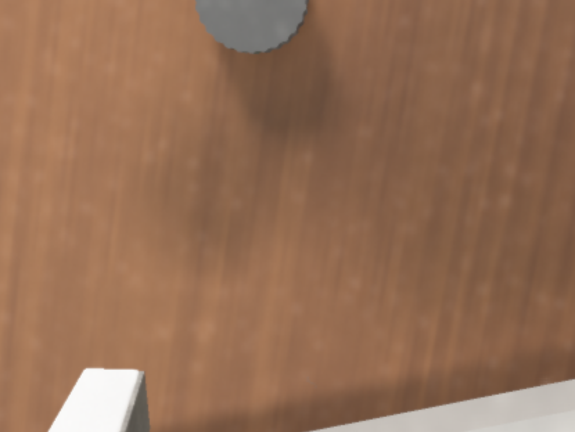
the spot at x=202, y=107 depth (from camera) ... 16 centimeters
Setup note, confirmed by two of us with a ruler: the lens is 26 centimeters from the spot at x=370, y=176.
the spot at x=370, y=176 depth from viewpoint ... 26 centimeters
